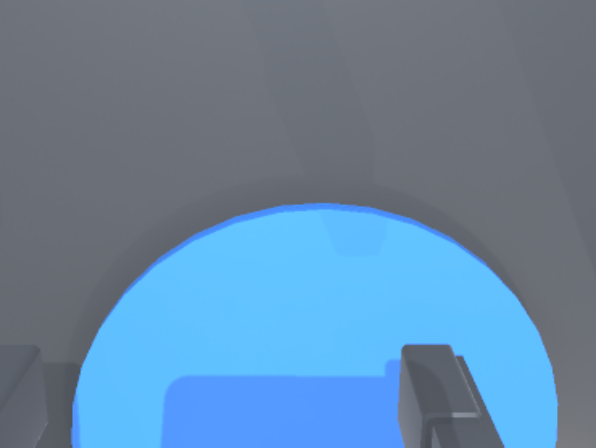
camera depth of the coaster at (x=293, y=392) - 139 mm
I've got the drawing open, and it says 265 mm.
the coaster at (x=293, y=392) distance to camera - 265 mm
